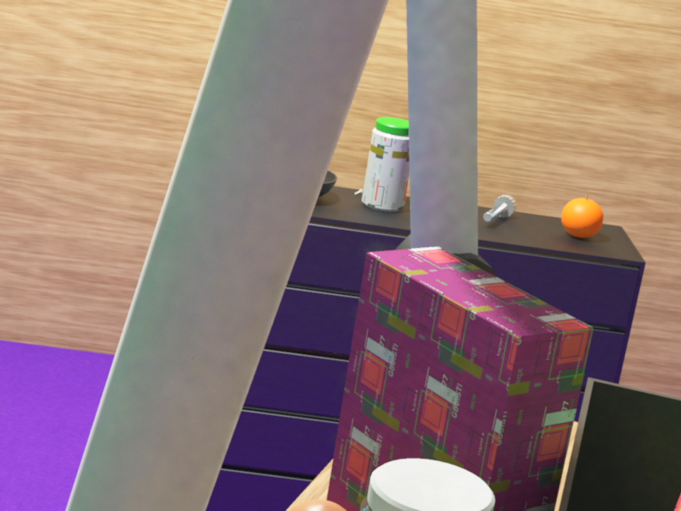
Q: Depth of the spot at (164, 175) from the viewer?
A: Roughly 313.9 cm.
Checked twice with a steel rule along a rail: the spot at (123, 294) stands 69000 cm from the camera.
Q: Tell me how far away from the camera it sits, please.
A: I think there's been a mix-up: it looks like 321.9 cm, not 69000 cm.
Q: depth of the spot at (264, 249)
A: Roughly 54.8 cm.
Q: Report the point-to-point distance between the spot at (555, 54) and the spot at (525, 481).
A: Roughly 223.2 cm.
